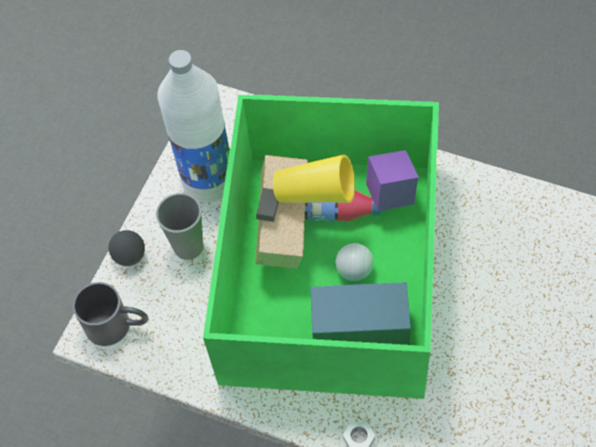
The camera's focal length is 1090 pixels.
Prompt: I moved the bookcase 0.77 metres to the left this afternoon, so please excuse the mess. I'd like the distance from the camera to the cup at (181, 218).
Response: roughly 1.68 metres

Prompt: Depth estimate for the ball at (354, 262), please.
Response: roughly 1.61 metres

